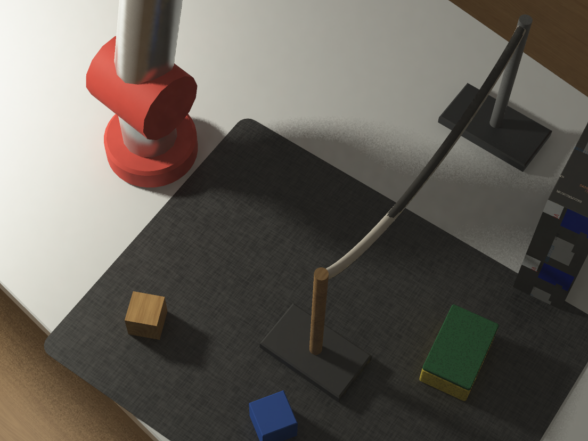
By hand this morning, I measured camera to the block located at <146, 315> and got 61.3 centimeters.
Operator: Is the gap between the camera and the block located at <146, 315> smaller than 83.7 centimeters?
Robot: Yes.
